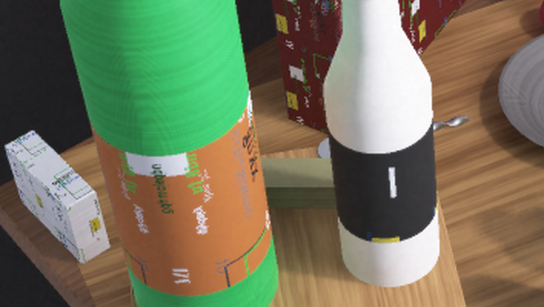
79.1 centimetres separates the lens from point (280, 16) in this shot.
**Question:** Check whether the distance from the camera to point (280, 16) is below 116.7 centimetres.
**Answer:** Yes

